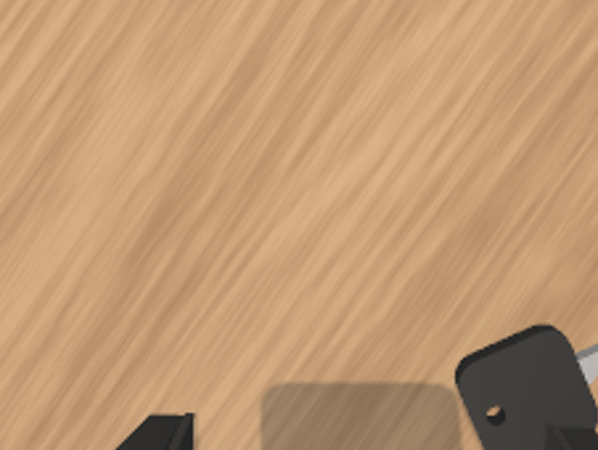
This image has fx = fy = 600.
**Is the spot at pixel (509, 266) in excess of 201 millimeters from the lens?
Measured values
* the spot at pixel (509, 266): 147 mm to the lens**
no

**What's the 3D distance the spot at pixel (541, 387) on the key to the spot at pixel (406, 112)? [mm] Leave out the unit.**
73

